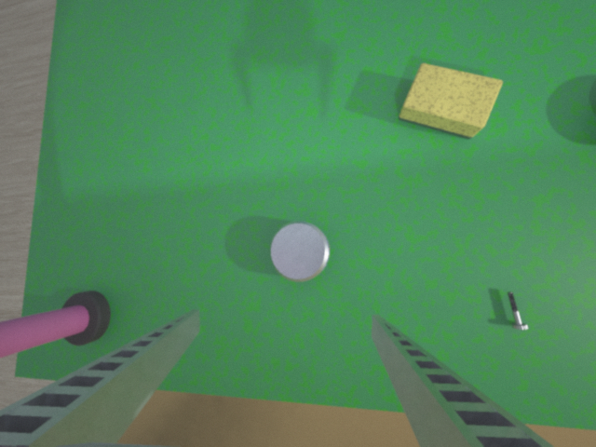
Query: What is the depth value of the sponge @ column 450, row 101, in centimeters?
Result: 30.5 centimetres
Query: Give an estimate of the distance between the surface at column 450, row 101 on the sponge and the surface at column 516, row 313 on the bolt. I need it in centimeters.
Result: 28 centimetres
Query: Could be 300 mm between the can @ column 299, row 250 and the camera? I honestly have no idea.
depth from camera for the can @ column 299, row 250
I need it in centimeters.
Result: 32.3 centimetres
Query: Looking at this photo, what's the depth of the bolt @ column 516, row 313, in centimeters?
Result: 28.5 centimetres
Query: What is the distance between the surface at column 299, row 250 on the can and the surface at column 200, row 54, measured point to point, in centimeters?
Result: 42.1 centimetres
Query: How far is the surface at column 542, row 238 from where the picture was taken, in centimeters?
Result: 29.7 centimetres
